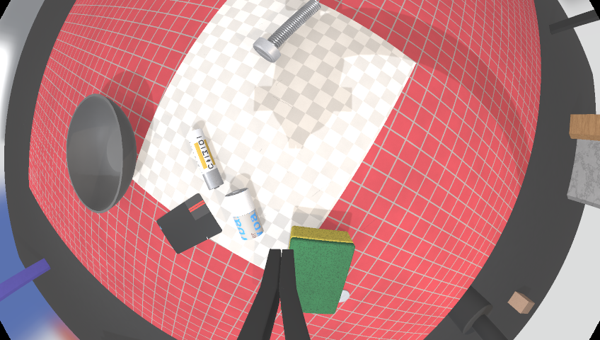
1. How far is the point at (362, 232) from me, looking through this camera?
0.23 m.
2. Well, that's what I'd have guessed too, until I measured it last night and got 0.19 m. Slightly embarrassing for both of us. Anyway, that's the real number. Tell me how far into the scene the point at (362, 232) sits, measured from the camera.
0.19 m.
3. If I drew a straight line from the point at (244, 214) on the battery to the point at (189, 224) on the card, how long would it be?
0.073 m.
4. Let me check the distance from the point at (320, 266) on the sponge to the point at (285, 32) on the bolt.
0.199 m.
